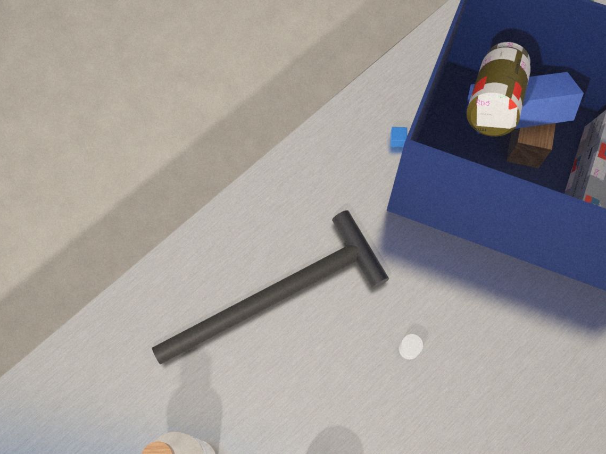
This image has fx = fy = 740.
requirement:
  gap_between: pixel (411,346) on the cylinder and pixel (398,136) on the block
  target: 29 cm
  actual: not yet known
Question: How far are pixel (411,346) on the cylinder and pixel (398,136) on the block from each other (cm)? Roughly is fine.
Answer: 30 cm

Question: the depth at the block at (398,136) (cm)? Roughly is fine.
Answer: 105 cm

